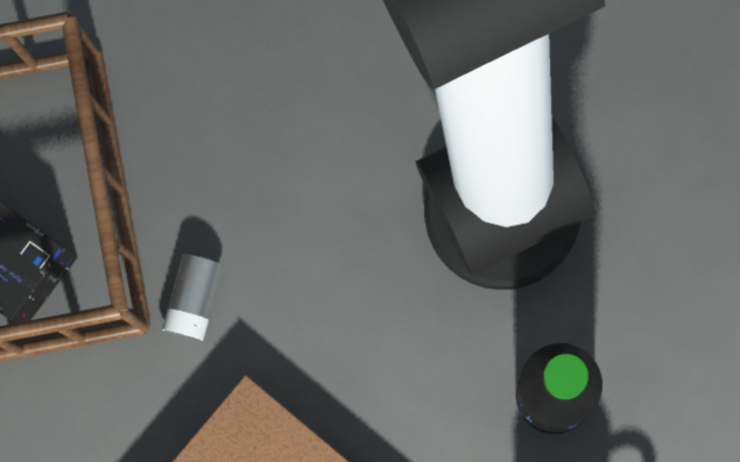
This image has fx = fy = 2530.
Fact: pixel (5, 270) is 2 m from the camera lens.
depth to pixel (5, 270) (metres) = 2
